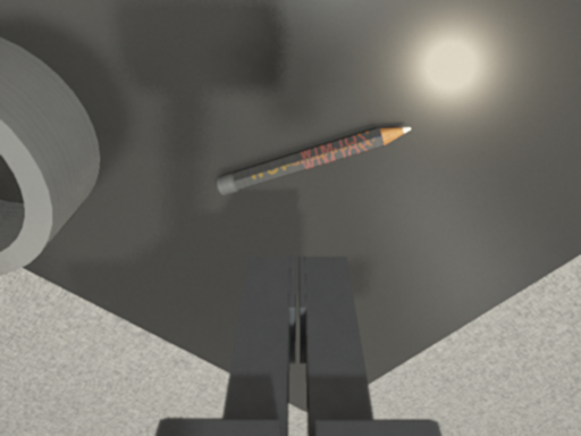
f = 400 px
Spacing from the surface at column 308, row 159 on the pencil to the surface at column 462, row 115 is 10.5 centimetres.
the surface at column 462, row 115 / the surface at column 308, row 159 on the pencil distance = 10.5 centimetres
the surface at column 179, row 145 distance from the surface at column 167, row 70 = 4.9 centimetres
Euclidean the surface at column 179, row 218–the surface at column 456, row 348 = 215.4 centimetres
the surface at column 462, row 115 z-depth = 26 centimetres
